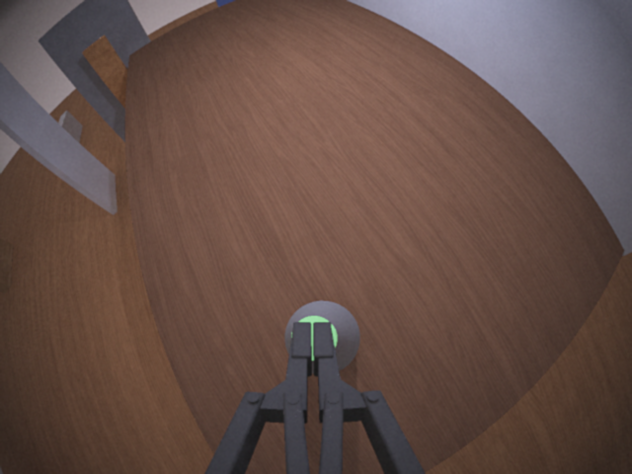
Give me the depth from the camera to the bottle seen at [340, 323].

0.202m

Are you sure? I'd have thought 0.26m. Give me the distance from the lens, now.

0.202m

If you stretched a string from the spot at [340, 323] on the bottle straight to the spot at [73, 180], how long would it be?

1.56m

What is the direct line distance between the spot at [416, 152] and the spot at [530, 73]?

0.37m

